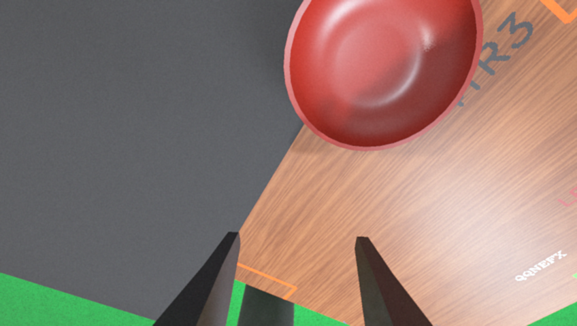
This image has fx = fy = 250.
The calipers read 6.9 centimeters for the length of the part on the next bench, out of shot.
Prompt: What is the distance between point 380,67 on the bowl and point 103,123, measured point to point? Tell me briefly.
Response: Looks like 20 centimeters.

